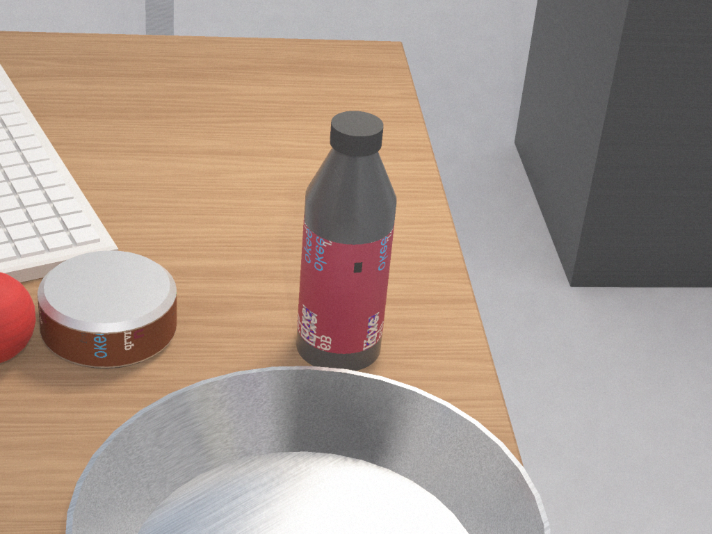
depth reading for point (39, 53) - 115.5 centimetres
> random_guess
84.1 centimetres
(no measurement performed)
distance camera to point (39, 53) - 115.5 centimetres
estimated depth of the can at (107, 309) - 80.6 centimetres
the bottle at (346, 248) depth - 77.5 centimetres
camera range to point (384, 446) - 75.5 centimetres
